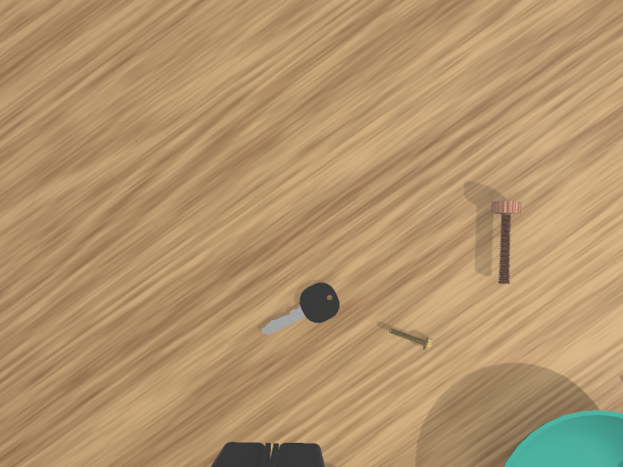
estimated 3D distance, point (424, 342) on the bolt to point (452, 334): 0.9 inches
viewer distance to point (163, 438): 15.6 inches
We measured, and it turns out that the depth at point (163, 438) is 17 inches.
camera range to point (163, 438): 17 inches
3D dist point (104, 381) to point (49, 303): 2.9 inches
